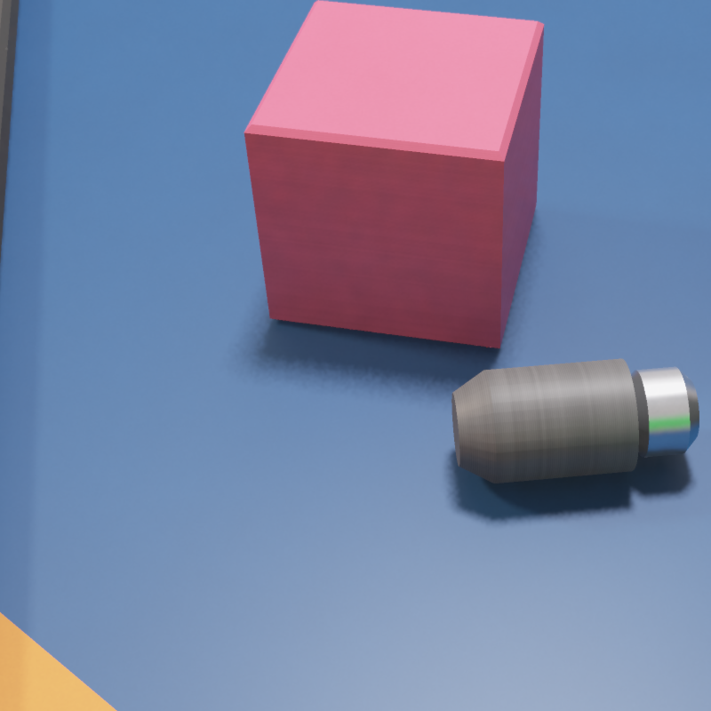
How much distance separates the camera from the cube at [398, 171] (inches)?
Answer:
11.1in, roughly.
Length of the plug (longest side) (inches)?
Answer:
I'd put the plug at 2in.
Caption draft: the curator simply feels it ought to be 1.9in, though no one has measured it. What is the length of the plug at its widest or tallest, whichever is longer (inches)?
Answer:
2in end to end.
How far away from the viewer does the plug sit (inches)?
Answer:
Estimated at 10.6in.
